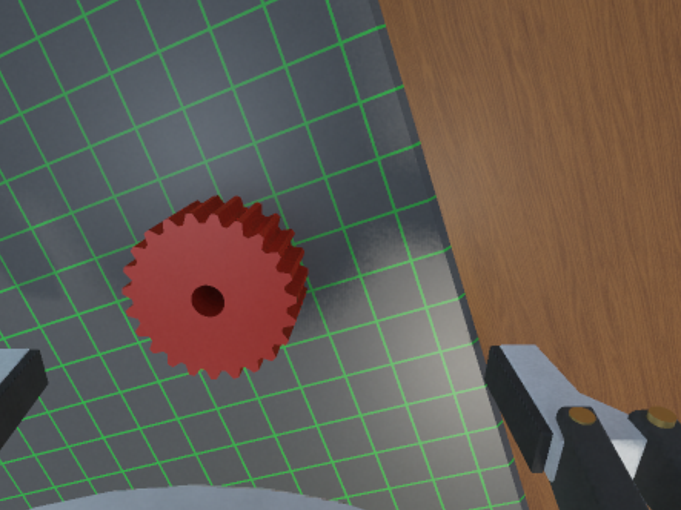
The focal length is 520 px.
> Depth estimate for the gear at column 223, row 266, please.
113 mm
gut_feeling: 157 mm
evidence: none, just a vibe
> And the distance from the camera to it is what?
113 mm
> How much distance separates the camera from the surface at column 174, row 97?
122 mm
